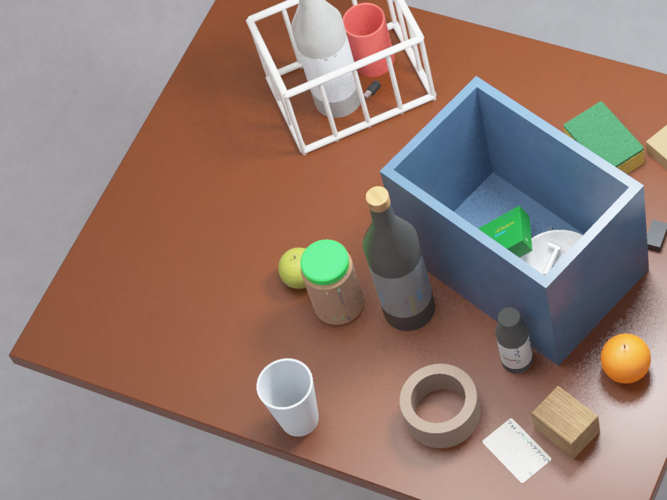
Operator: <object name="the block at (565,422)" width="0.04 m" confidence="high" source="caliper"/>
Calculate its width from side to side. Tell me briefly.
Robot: Edge to edge, the block at (565,422) spans 0.04 m.
